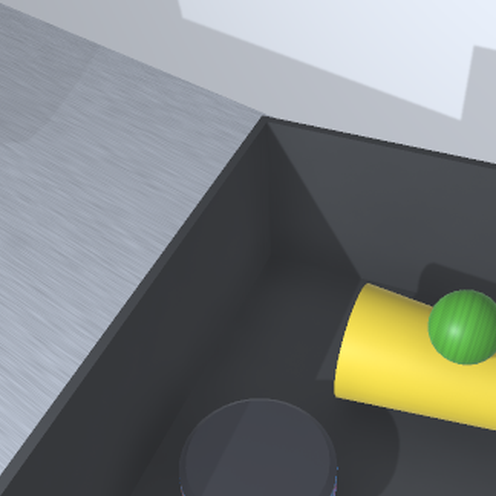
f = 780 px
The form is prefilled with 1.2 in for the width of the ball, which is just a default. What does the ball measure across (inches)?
1.5 in.

